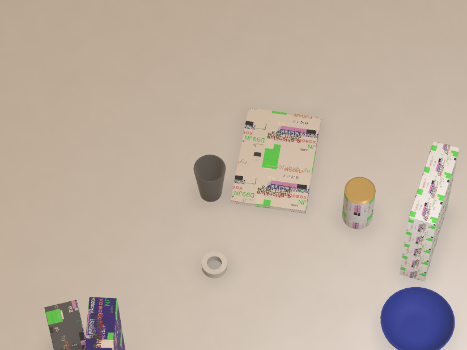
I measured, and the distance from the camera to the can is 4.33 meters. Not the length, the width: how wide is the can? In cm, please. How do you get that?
Distance from the camera = 433.0 cm, as given
Endpoints: (343, 201), (373, 204)
Size in the image = √((373 − 343)² + (204 − 201)²) = 30 px
Focal length ≈ 1710 px
Actual size = distance from the camera × size in the image ÷ focal length = 433.0 × 30 ÷ 1710 = 7.6 cm
